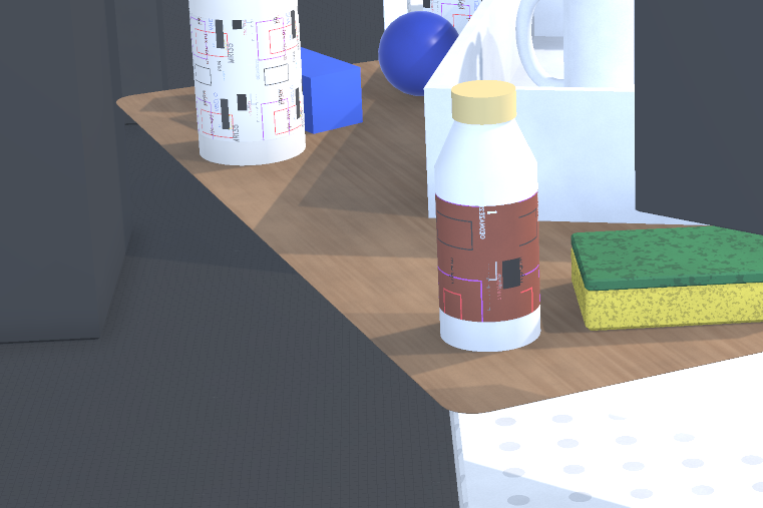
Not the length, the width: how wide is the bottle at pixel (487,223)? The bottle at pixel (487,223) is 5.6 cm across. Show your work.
True size = 5.6 cm (your figure)
Answer: 5.6 cm
